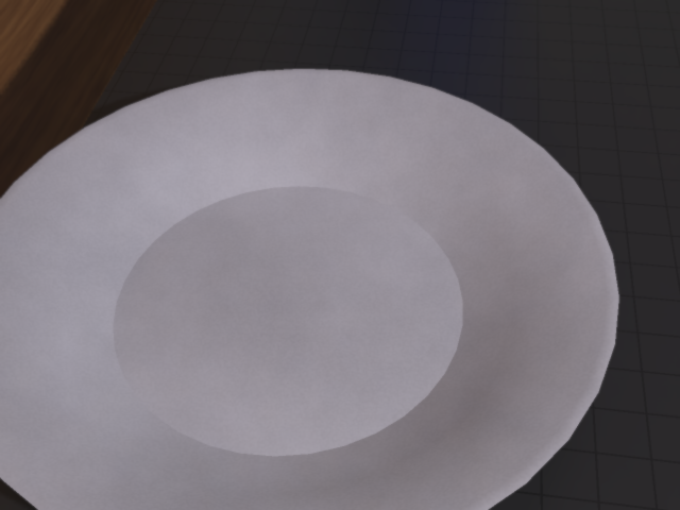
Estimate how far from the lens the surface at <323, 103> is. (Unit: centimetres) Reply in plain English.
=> The camera is separated from the surface at <323, 103> by 28.7 cm.
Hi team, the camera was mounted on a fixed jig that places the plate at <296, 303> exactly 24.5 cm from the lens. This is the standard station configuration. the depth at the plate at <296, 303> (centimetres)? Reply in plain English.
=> The camera is separated from the plate at <296, 303> by 24.5 cm.
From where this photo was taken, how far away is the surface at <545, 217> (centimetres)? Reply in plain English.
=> The distance from the camera to the surface at <545, 217> is 24.6 cm.
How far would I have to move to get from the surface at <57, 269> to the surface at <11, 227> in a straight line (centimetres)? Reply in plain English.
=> The distance from the surface at <57, 269> to the surface at <11, 227> is 1.8 cm.
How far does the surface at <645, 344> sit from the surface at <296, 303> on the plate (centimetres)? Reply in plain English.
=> Between the surface at <296, 303> on the plate and the surface at <645, 344>, the distance is 9.9 cm.
